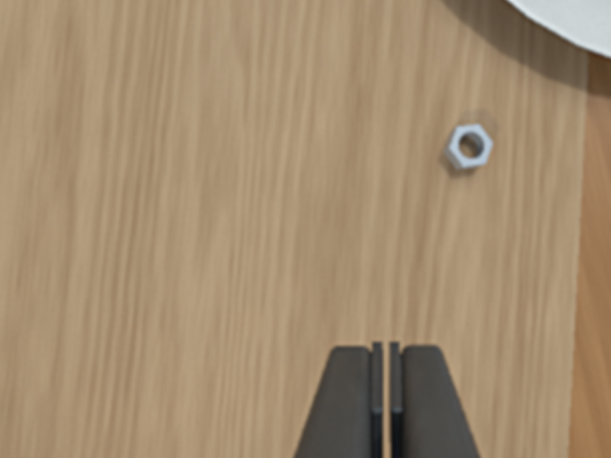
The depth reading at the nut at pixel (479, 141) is 36 cm.
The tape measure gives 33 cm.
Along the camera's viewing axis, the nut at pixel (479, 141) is 33 cm out.
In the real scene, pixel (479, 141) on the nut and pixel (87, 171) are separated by 11 cm, point to point.
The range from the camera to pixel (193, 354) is 31 cm.
